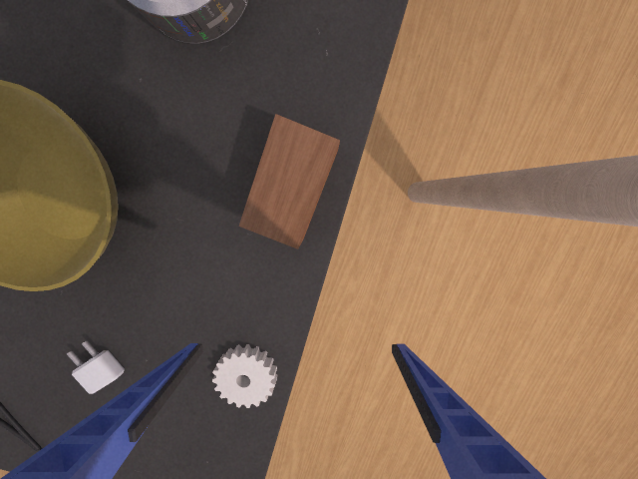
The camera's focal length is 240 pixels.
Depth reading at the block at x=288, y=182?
0.153 meters.
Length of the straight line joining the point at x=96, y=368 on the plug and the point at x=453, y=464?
0.279 meters.
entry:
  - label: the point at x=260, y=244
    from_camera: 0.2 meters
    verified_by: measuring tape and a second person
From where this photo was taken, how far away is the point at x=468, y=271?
1.143 meters.
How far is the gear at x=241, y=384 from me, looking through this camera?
0.215 meters.
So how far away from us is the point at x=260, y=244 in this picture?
0.2 meters.
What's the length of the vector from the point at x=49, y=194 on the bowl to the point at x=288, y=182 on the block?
0.201 meters.
